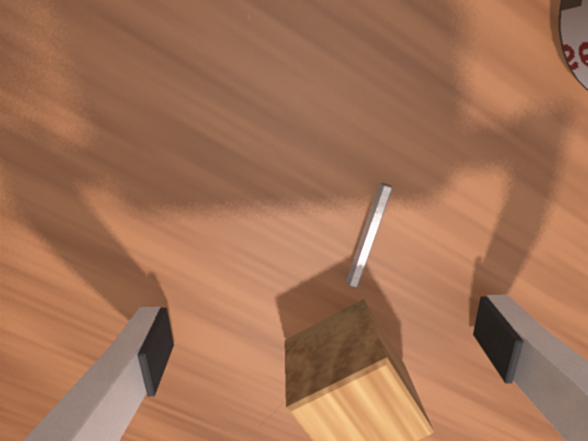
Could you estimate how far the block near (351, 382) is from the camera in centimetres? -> 10.1
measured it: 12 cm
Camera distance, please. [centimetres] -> 12
